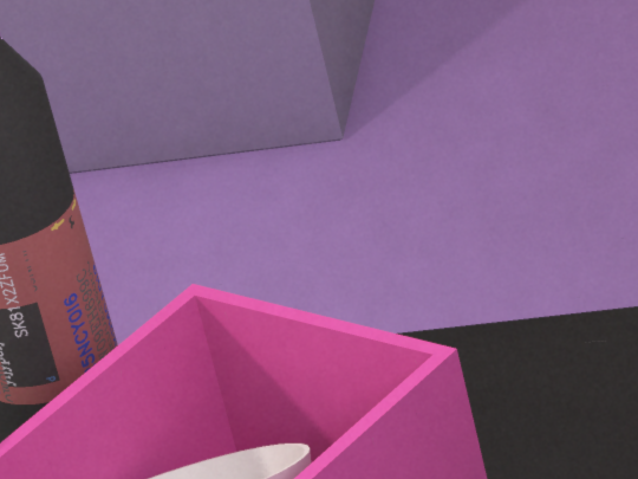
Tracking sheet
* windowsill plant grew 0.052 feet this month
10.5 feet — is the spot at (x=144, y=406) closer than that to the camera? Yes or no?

Yes.

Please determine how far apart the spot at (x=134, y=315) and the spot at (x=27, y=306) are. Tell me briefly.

Around 4.5 feet, point to point.

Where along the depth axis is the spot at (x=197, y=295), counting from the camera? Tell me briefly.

Approximately 8.2 feet.

